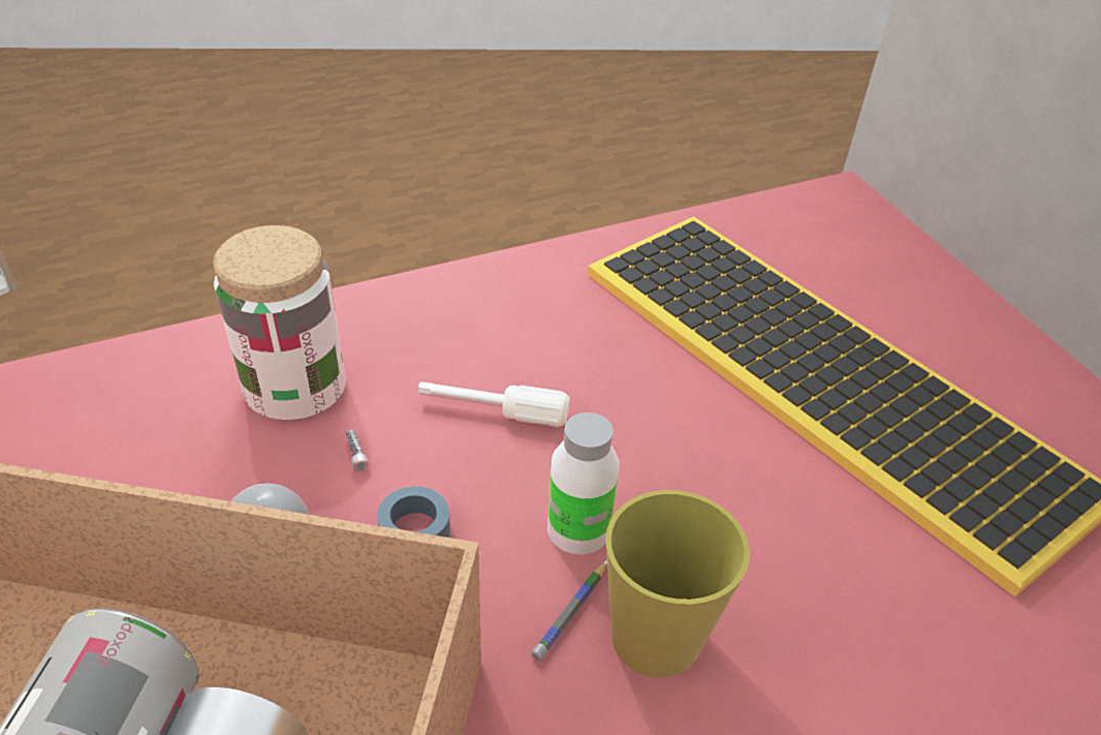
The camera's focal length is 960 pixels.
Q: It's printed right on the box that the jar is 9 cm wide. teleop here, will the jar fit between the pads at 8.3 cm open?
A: no
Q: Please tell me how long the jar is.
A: 16.3 cm end to end.
